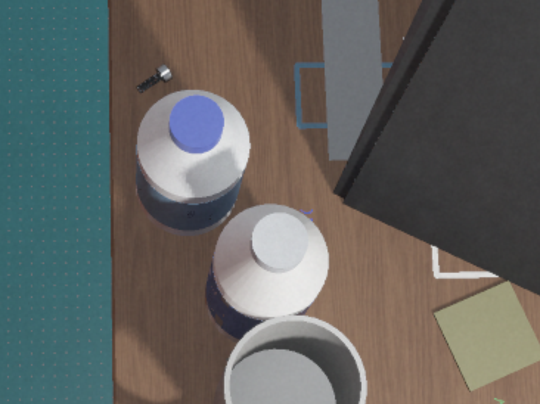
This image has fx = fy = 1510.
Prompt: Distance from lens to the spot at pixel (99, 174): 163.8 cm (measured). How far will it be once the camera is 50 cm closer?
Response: Going by the figure you gave, it's 113.8 cm.

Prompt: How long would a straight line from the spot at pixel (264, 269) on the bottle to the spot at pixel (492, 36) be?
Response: The distance from the spot at pixel (264, 269) on the bottle to the spot at pixel (492, 36) is 18.3 cm.

